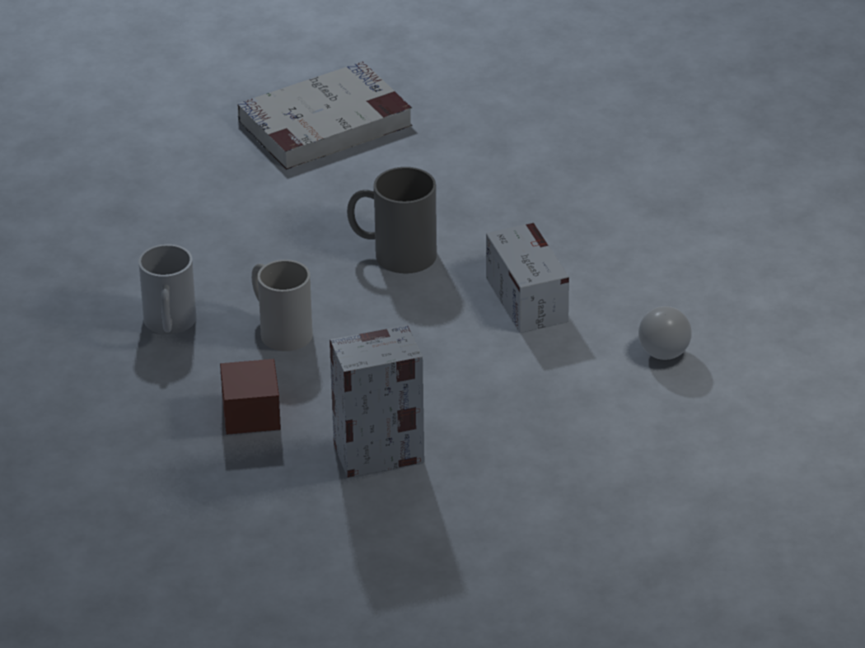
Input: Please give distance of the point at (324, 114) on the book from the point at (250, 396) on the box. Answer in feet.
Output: 2.1
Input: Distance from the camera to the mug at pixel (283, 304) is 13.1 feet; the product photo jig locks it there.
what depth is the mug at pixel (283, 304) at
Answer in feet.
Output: 13.1
